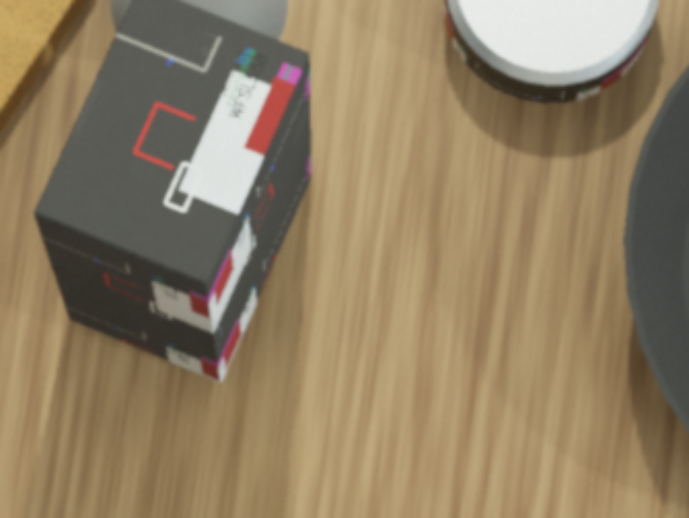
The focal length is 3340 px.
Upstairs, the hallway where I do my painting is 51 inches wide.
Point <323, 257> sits 52.2 inches from the camera.
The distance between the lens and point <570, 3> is 51.8 inches.
